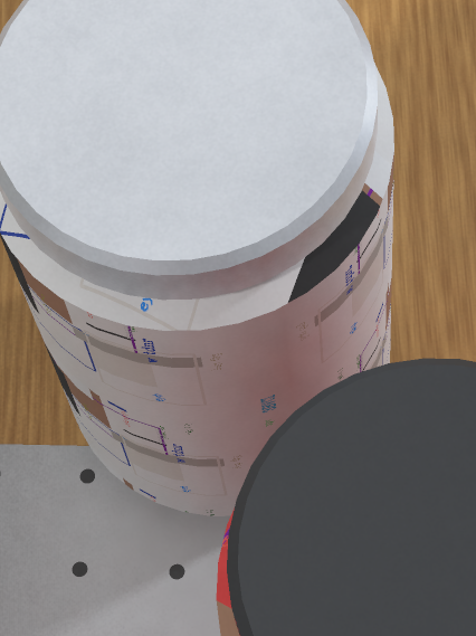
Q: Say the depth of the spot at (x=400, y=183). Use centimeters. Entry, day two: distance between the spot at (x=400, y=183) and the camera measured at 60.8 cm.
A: 60.8
